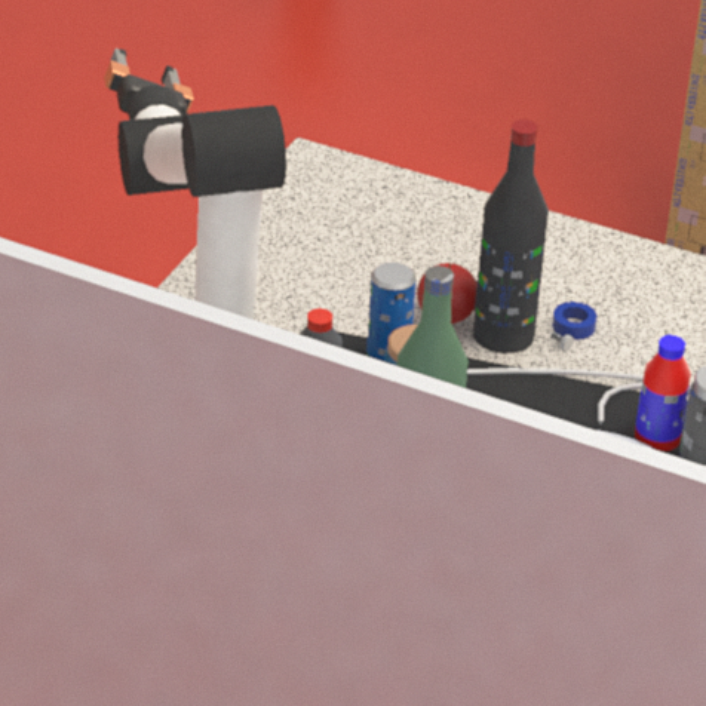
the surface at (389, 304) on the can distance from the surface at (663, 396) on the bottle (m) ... 0.33
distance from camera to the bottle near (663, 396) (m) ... 2.71
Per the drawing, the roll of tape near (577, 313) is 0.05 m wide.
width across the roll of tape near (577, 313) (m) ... 0.05
